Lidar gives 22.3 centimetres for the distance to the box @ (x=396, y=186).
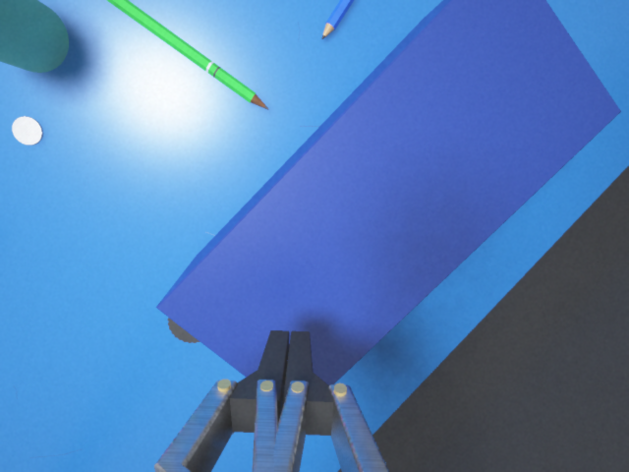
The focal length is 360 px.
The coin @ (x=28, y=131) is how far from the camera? 29.9 centimetres
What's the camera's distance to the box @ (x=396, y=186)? 22.3 centimetres
